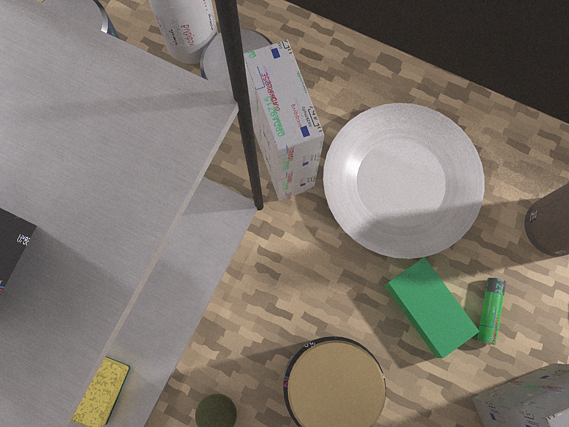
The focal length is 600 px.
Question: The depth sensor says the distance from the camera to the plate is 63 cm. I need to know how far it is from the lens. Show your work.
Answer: Depth ~ 63.0 cm (given)
Answer: 63.0 cm
